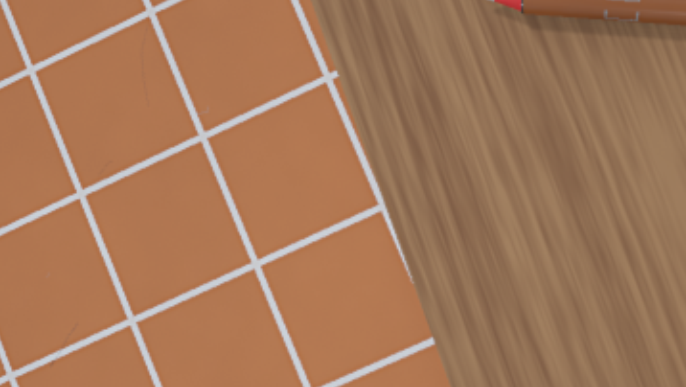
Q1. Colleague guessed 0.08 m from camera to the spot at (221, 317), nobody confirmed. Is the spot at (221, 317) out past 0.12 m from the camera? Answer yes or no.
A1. Yes.

